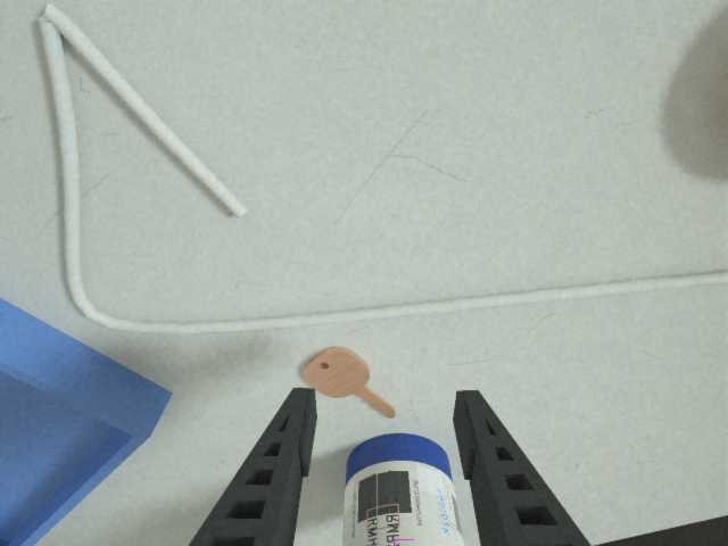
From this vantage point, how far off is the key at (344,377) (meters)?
0.184 metres
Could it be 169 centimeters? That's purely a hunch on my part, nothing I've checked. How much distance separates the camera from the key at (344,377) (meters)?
0.184 metres
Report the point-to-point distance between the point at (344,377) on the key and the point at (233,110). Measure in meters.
0.113 metres
